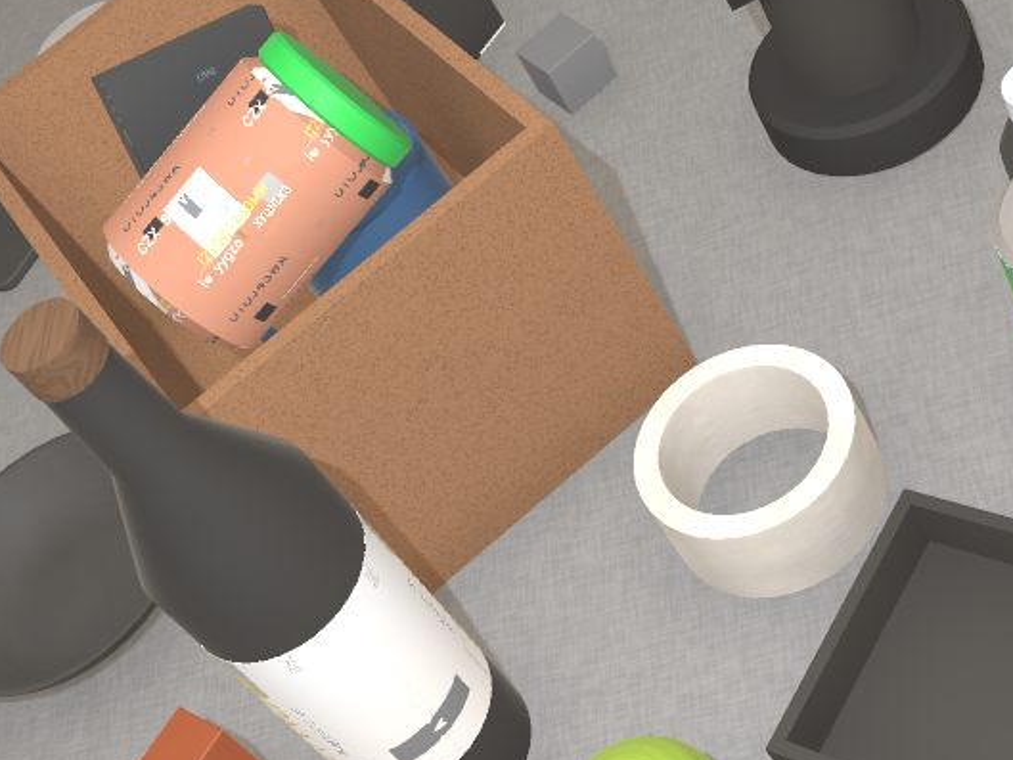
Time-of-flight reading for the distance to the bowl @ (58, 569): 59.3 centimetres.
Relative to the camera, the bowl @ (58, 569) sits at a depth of 59.3 centimetres.
